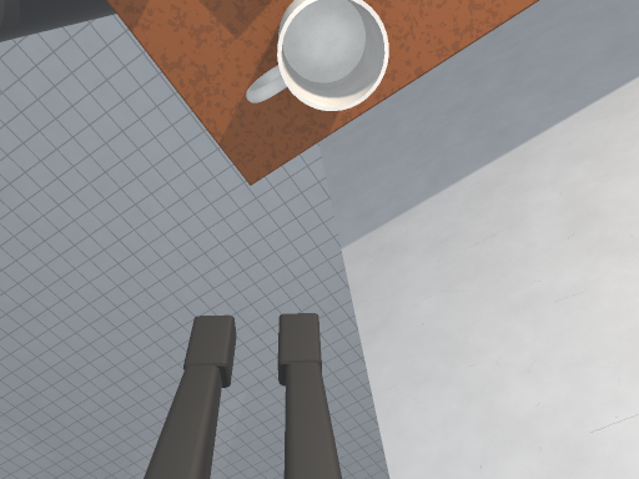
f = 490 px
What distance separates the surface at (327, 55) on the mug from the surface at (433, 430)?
0.353 m

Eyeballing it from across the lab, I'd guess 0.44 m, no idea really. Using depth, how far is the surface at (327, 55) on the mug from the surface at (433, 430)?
0.353 m

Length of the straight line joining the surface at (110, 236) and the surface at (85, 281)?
0.186 m

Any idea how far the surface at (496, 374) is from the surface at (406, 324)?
0.137 m

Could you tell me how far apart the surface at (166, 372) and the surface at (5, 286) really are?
0.571 m

